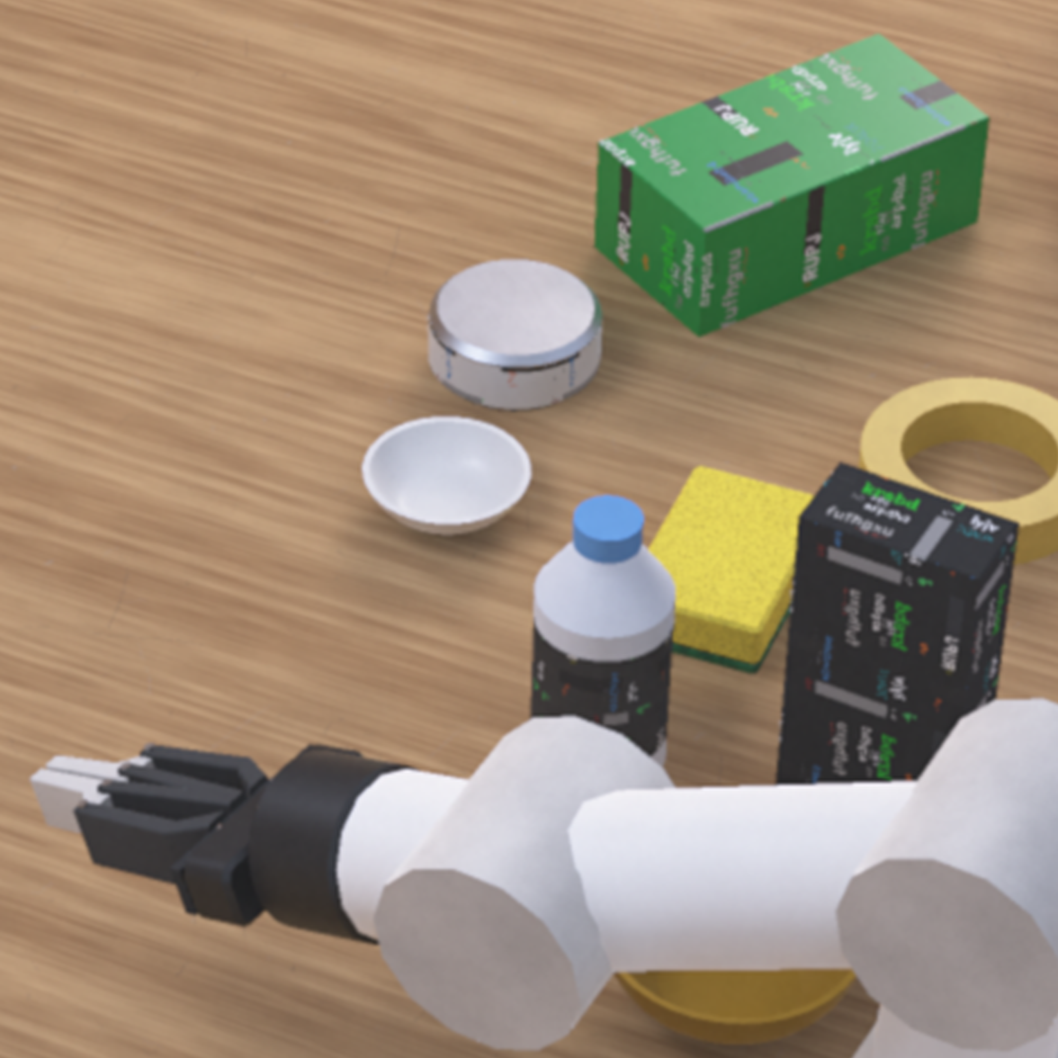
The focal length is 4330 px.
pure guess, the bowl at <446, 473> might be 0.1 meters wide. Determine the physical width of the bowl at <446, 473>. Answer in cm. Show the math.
Depth ≈ 206.4 cm
Edges: (363, 474), (530, 474)
Span in pixels = 530 - 363 = 167 px
Actual span = depth * span in pixels / focal length = 206.4 * 167 / 4330 = 8.0 cm
